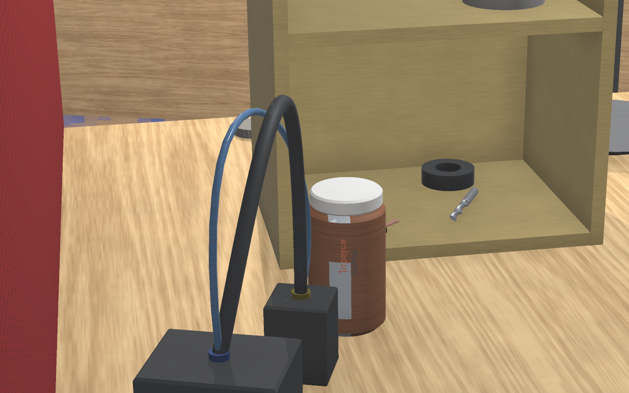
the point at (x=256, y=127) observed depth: 1584 mm
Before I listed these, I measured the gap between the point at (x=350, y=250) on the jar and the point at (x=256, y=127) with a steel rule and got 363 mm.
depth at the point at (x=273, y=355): 945 mm
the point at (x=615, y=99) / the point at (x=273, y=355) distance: 1194 mm
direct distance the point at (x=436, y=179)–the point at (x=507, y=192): 85 mm
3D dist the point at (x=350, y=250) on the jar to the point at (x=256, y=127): 363 mm
